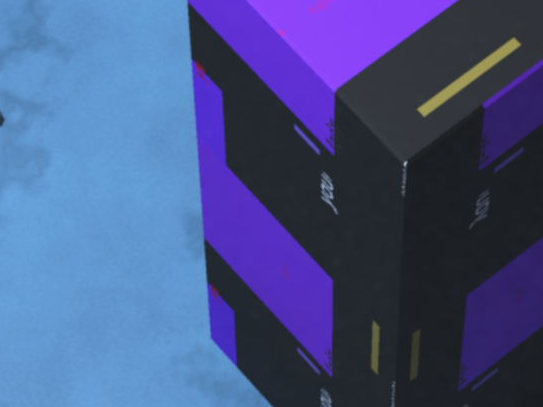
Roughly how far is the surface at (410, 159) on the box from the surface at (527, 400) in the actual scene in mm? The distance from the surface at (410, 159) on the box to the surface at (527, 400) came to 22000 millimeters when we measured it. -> About 194 millimeters, going by the photo. Is 22000 millimeters a typo?
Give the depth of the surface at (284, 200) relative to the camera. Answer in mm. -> 750 millimeters
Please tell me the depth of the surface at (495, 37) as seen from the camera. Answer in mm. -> 682 millimeters
